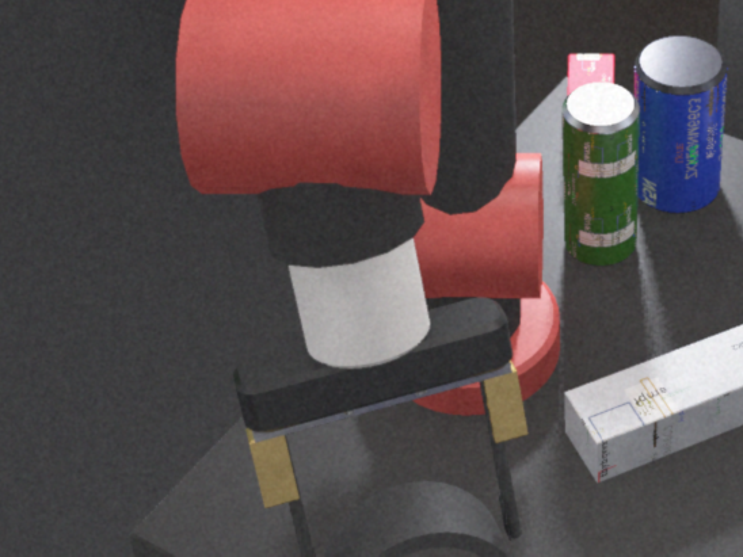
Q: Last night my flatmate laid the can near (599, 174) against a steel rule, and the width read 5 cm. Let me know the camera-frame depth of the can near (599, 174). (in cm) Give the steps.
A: Real span ≈ 5.0 cm (from the question)
Opposite edges: (563, 174), (637, 174)
Apparent span = 637 - 563 = 74 px
Focal length ≈ 1720 px
Depth = focal length · real span / apparent span = 1720 · 5.0 / 74 = 116.2 cm
